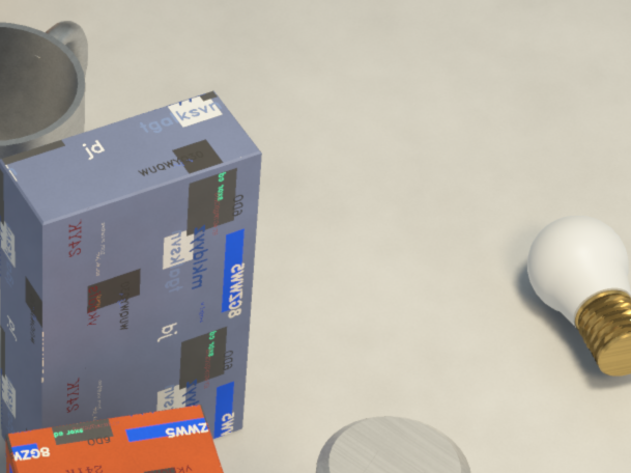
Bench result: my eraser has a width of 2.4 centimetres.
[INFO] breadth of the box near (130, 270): 9.7 centimetres.
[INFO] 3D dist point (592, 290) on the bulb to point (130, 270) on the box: 22 centimetres.
